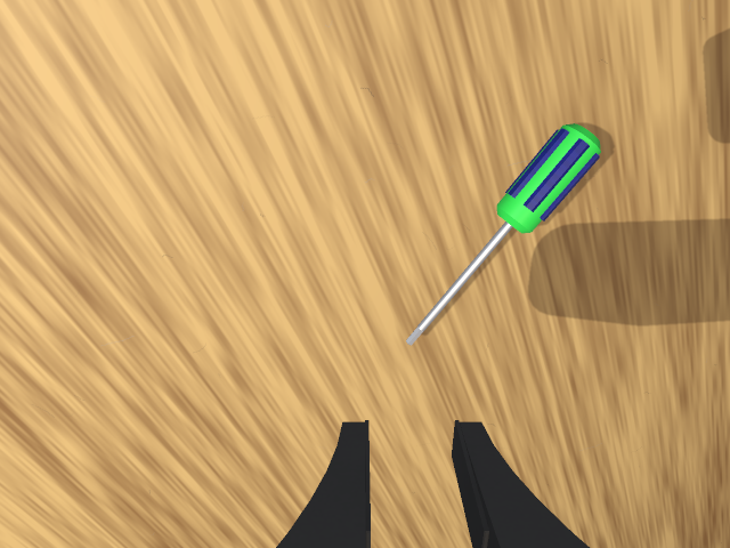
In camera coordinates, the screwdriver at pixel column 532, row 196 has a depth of 20.6 cm.
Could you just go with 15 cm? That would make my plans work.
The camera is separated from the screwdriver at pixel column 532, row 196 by 20.6 cm.
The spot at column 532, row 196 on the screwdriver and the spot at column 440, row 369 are 10.9 cm apart.
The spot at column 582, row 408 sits 29.8 cm from the camera.
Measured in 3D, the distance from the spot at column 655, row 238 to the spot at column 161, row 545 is 33.4 cm.
